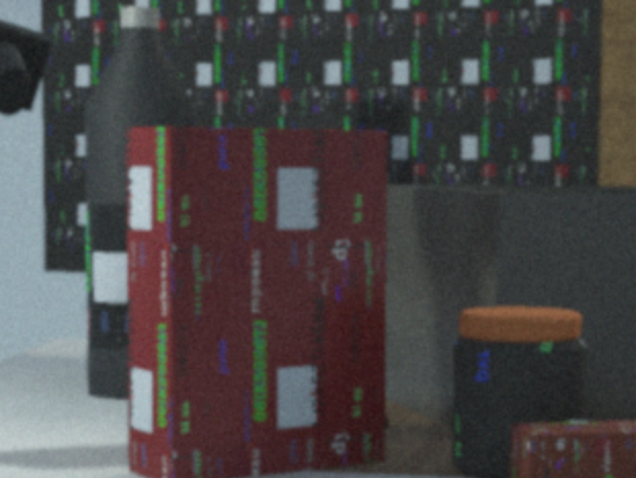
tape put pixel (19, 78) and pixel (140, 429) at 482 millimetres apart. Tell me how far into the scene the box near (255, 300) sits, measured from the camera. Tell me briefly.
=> Depth: 1280 millimetres.
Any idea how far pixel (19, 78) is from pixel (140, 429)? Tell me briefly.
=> 482 millimetres
